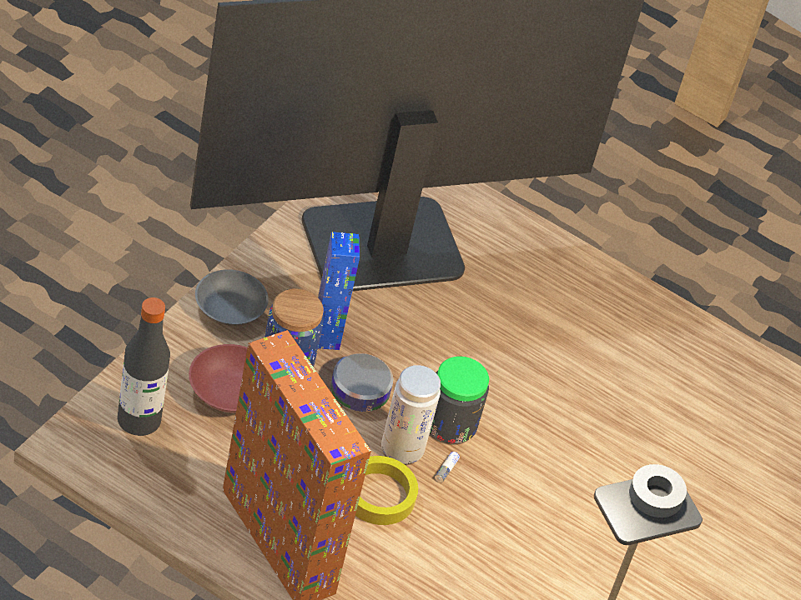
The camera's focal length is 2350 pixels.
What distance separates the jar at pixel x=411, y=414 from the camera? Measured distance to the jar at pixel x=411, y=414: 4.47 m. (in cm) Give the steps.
Depth = 447.0 cm (as stated)
Answer: 447.0 cm
